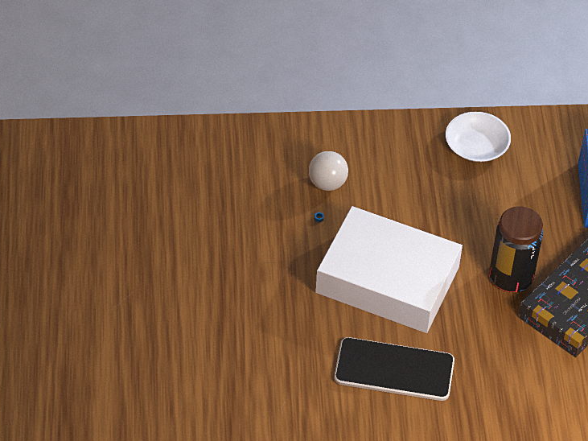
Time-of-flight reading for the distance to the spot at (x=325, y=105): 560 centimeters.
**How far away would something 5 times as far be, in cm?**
2800 cm.

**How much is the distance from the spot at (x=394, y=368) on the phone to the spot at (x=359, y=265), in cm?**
Around 21 cm.

